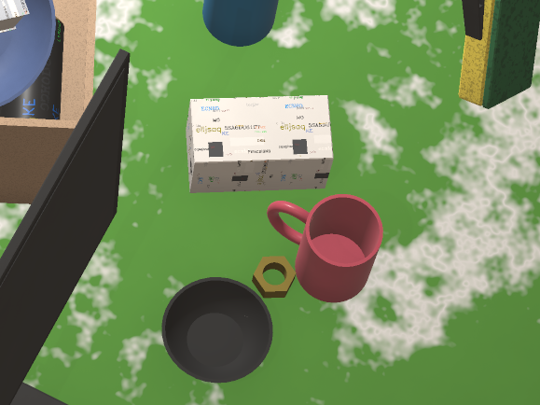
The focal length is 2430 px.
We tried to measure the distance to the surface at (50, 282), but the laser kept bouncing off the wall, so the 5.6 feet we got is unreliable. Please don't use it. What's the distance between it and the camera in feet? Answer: 6.1
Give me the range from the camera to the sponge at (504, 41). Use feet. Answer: 5.8
